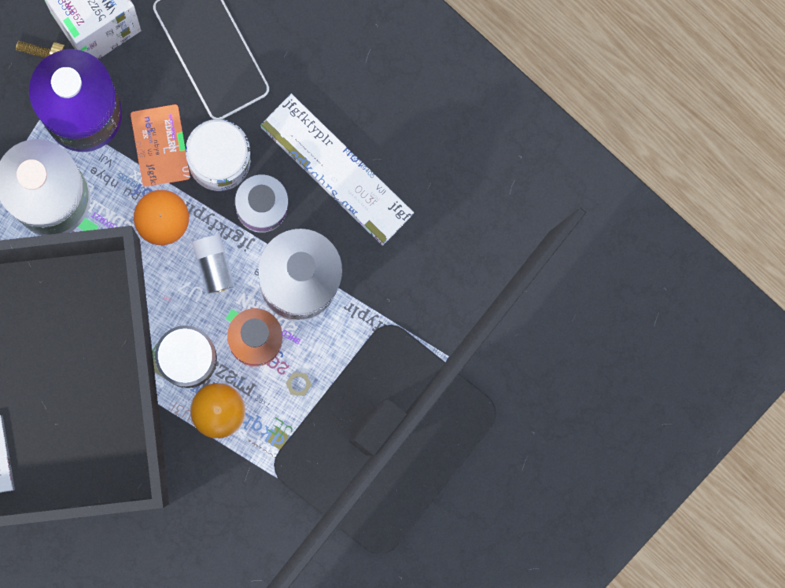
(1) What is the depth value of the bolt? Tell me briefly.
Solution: It's roughly 3.63m from the lens.
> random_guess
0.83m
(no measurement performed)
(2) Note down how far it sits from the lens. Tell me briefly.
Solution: About 3.63m.
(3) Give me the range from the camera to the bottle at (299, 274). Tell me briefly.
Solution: 3.32m.
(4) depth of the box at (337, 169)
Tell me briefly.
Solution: Estimated at 3.61m.
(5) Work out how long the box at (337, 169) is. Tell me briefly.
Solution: I make the box at (337, 169) about 0.19m.
